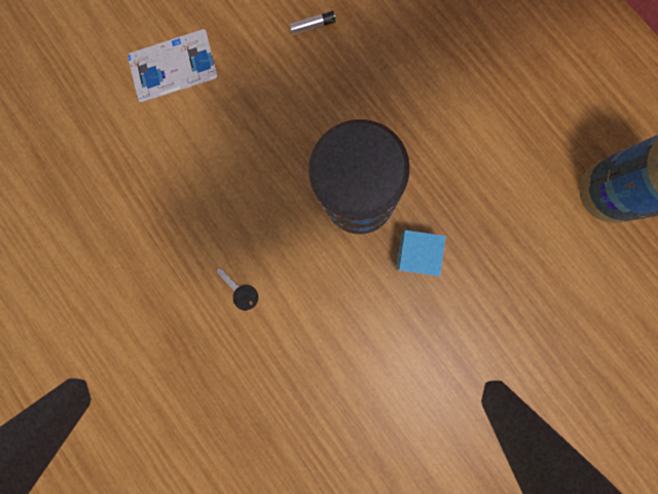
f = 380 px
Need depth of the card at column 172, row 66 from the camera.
About 0.389 meters.

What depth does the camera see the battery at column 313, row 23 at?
About 0.369 meters.

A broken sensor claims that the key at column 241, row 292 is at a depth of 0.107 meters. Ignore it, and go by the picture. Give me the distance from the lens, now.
About 0.367 meters.

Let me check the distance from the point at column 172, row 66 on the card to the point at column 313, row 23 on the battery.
About 0.15 meters.

